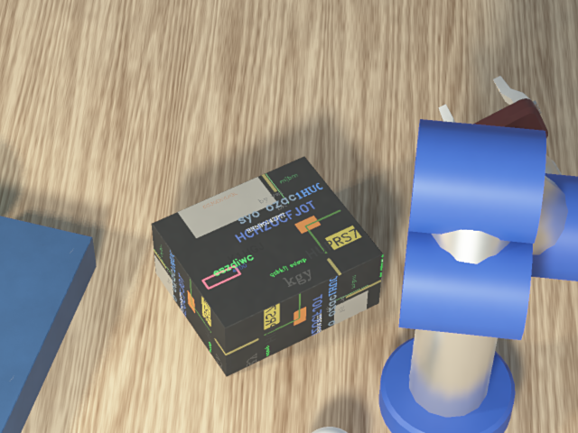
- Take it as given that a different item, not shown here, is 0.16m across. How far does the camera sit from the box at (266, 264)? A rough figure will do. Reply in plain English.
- 1.5m.
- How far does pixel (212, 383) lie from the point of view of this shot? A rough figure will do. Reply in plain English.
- 1.5m or so.
